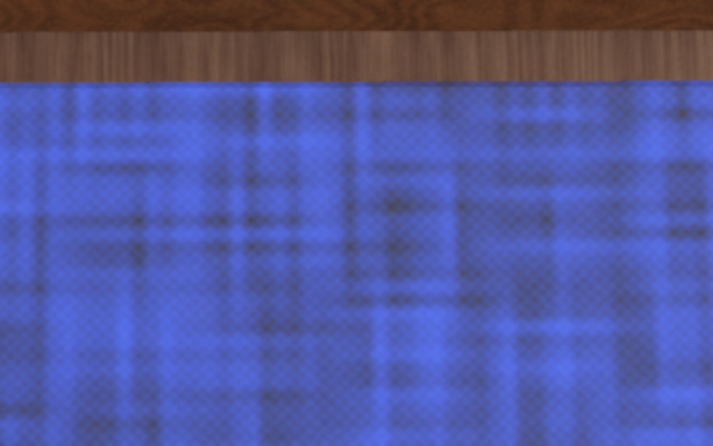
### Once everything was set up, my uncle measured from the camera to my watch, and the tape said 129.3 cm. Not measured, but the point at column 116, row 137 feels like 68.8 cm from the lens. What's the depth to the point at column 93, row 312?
Close to 81.7 cm.

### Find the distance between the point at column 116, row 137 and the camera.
Its depth is about 82.8 cm.

